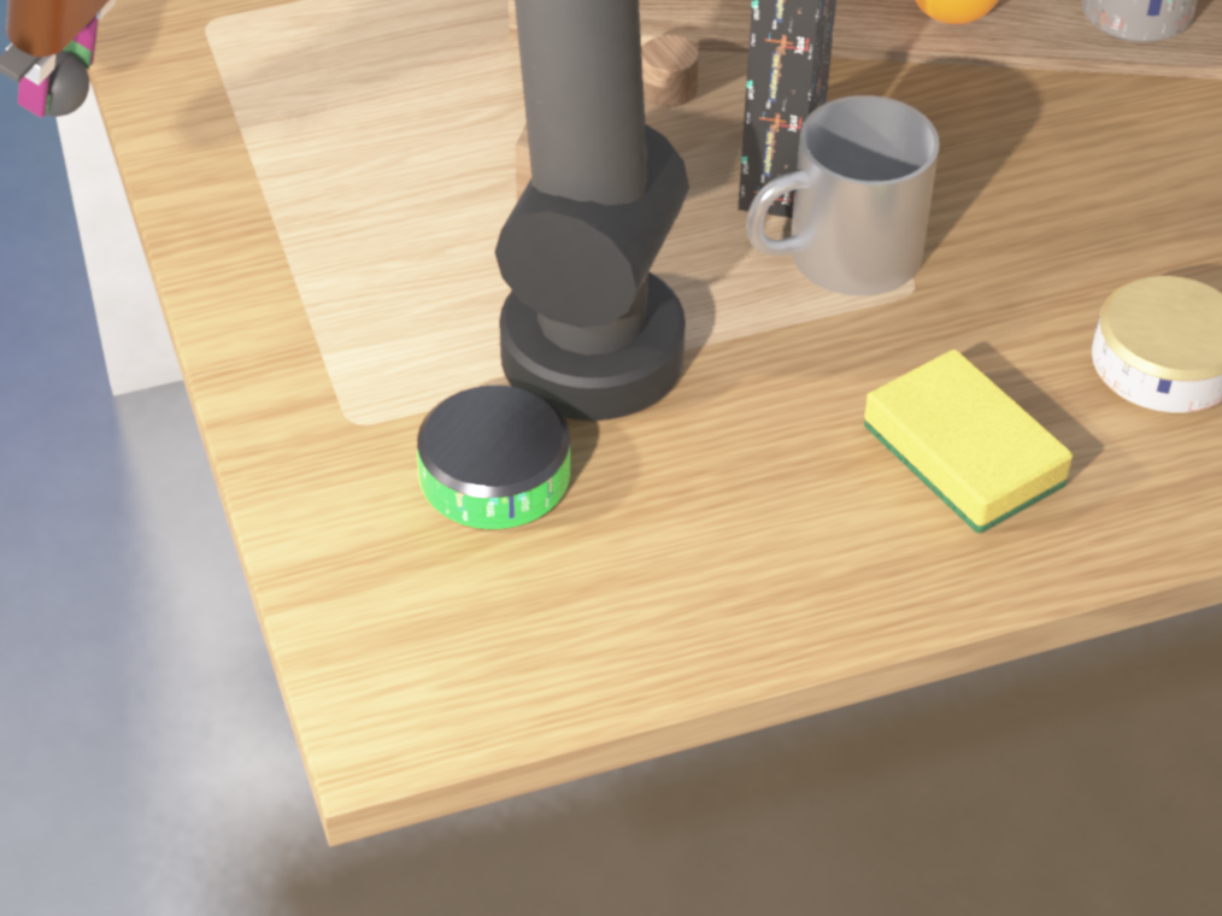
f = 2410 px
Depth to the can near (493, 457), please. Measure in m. 1.32 m
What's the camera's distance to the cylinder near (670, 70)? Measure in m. 1.55 m
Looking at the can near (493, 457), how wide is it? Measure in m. 0.08 m
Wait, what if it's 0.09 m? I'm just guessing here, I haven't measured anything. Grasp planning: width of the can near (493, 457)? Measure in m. 0.08 m
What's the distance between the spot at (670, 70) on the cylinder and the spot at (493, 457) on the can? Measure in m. 0.36 m
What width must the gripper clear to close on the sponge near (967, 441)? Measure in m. 0.07 m
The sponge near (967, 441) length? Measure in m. 0.1 m
